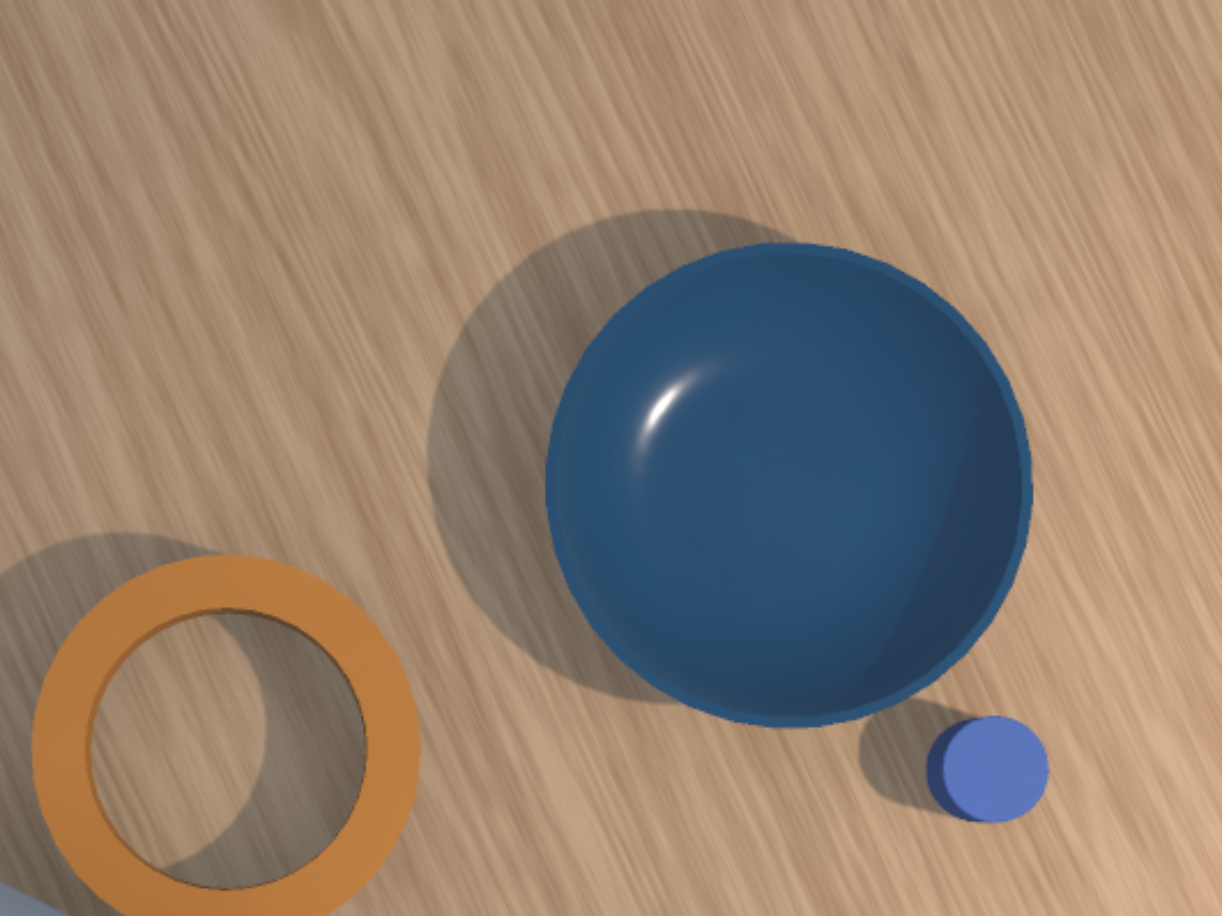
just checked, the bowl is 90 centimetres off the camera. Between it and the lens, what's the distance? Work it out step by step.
Depth = 90.0 cm, as given
So the depth is 90.0 cm.
